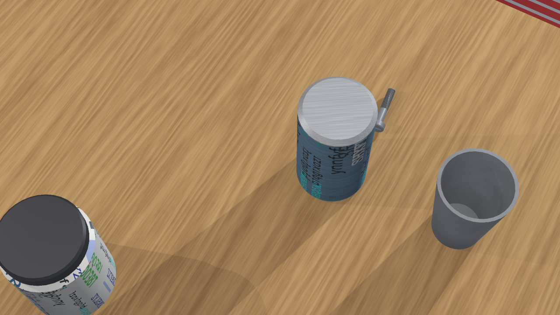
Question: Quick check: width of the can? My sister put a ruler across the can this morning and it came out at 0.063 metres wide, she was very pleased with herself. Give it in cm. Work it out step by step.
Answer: True size = 6.3 cm (from the question)
No estimate is needed, so the answer is 6.3 cm.
